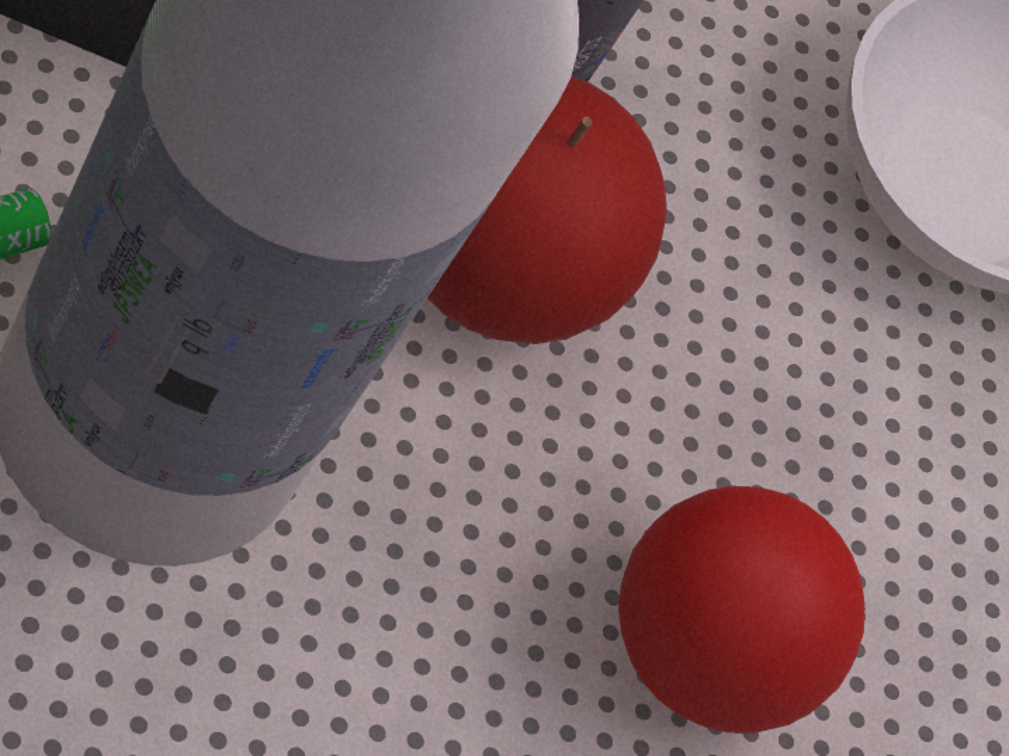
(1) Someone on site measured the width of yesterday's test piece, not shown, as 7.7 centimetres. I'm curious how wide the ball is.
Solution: About 5.6 centimetres.
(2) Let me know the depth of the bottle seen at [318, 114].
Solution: About 55.8 centimetres.
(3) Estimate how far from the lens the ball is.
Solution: About 69.8 centimetres.
